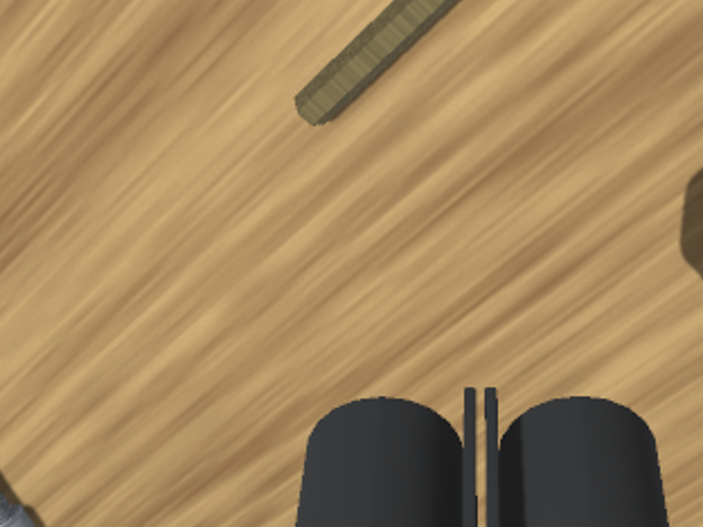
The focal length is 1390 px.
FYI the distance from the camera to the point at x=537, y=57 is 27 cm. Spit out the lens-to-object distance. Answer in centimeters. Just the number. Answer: 27
